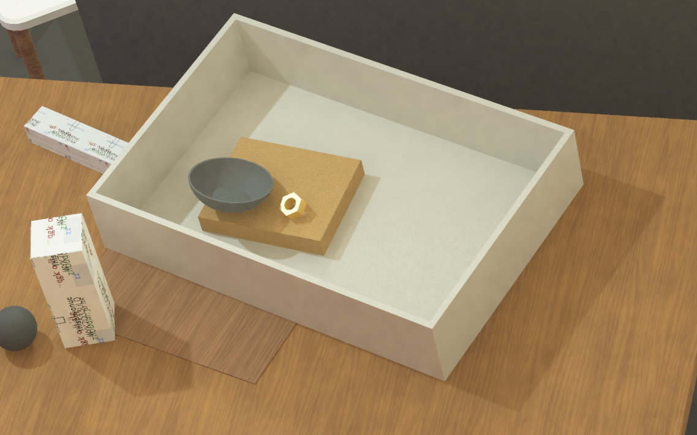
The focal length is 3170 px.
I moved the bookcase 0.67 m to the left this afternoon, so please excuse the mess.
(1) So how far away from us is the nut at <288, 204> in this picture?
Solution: roughly 4.67 m
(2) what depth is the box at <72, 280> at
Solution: roughly 4.51 m
